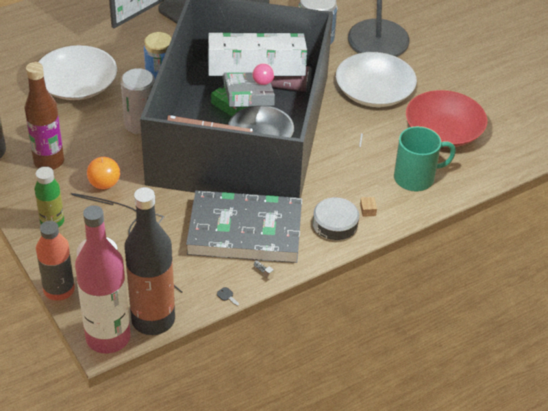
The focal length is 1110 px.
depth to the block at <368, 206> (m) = 2.09
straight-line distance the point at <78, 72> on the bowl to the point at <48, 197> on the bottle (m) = 0.46
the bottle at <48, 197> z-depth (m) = 2
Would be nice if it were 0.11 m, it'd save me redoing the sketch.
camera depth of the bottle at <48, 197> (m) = 2
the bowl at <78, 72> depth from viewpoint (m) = 2.37
